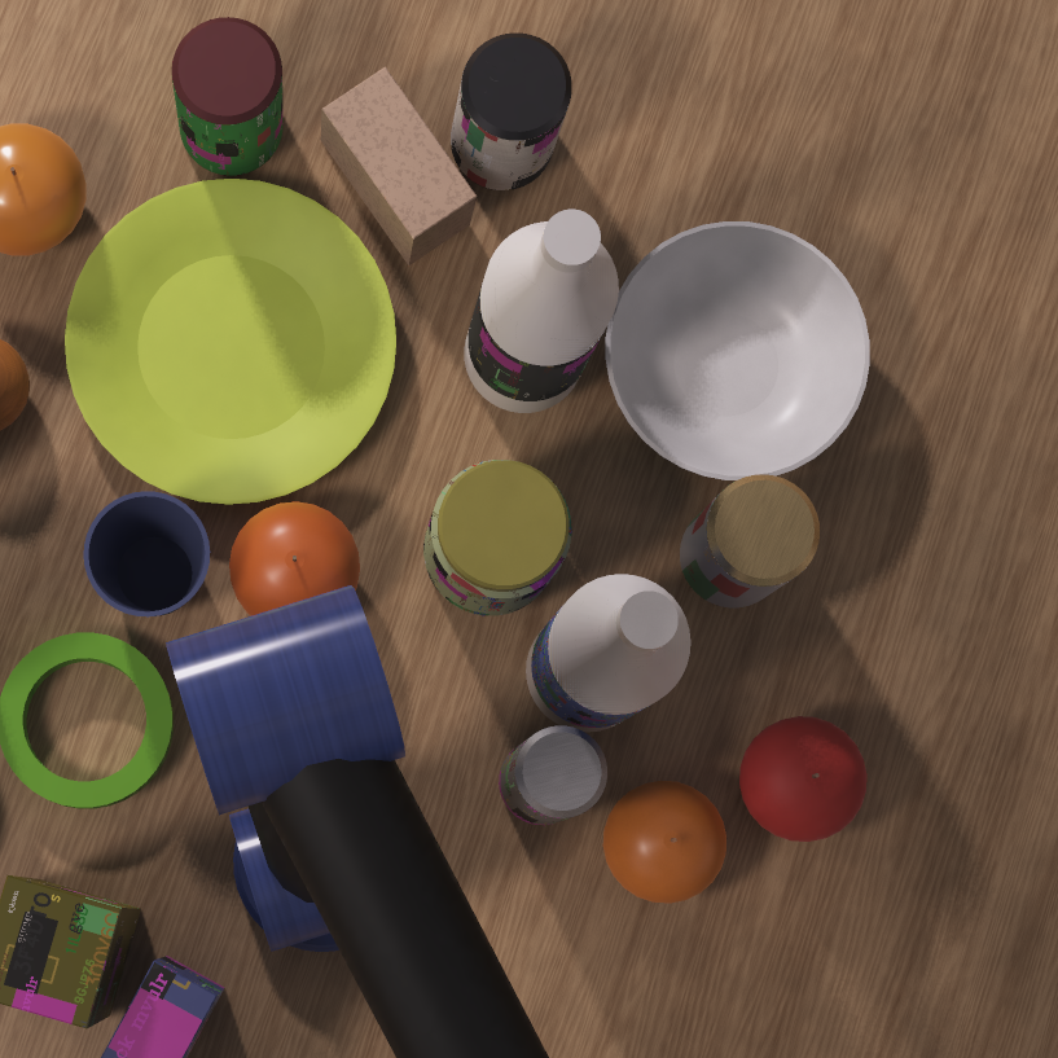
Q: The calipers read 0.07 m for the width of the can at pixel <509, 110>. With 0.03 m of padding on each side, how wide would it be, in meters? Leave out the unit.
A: 0.13
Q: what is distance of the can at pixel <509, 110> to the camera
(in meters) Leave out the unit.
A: 1.78
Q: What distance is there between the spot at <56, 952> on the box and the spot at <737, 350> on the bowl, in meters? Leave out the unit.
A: 0.64
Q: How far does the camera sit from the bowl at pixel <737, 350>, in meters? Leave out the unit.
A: 1.89
